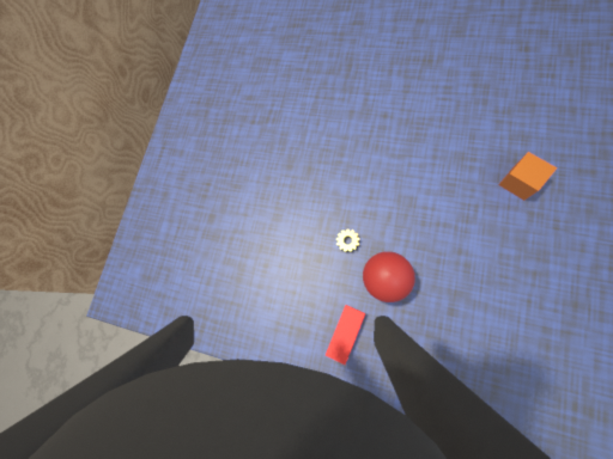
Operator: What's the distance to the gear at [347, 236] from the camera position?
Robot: 0.338m
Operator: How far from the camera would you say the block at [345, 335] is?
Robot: 0.309m
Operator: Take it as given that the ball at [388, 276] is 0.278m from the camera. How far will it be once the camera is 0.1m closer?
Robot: 0.178m
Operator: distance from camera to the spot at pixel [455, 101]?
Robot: 0.358m
